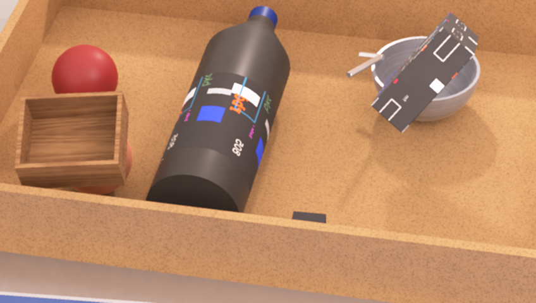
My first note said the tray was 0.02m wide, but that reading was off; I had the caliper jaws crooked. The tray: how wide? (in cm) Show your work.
Distance from the camera ≈ 168.3 cm
Edge pixels: (17, 142), (127, 137)
Span in the image = √((127 − 17)² + (142 − 137)²) = 110 px
Focal length ≈ 1840 px
Physical span = distance from the camera × span in the image ÷ focal length = 168.3 × 110 ÷ 1840 = 10.1 cm
